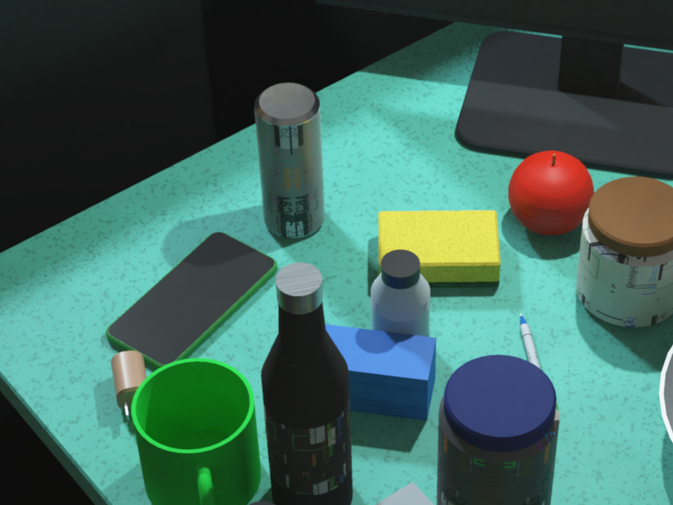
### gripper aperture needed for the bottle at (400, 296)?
around 0.05 m

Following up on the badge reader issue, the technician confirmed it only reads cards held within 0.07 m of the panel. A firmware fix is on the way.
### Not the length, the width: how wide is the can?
around 0.05 m

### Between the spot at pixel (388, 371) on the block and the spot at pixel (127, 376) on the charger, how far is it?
around 0.2 m

